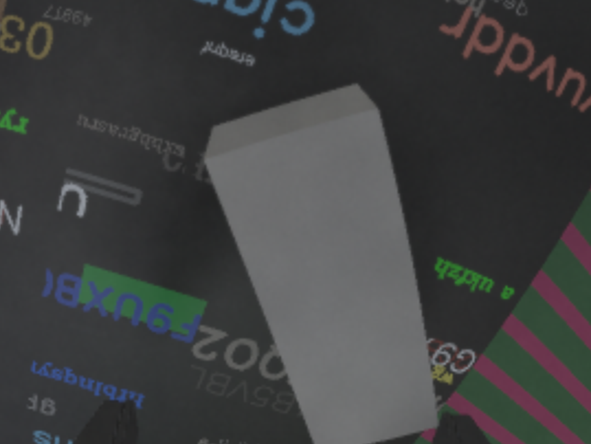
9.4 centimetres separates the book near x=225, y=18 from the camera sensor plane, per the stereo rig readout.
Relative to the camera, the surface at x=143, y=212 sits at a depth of 10.9 centimetres.
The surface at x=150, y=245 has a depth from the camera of 11.2 centimetres.
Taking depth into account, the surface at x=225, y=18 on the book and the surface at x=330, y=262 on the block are 4.7 centimetres apart.
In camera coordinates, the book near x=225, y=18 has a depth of 9.4 centimetres.
